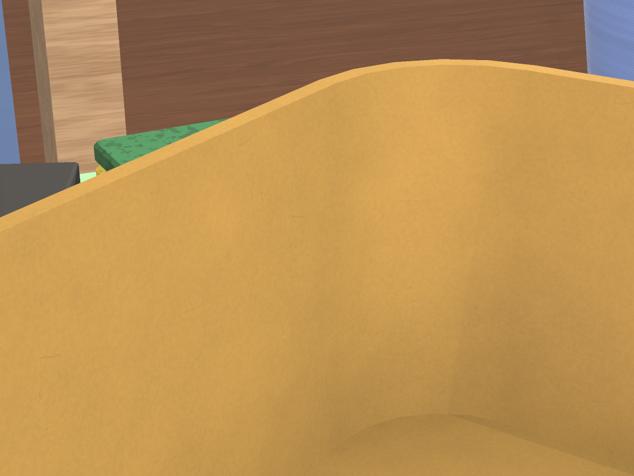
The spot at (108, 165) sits 0.346 m from the camera.
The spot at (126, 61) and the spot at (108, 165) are 3.346 m apart.
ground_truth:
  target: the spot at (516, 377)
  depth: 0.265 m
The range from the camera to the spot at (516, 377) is 0.265 m.
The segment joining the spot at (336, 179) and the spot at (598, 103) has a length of 0.051 m.
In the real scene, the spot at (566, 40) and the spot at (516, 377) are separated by 3.614 m, point to point.
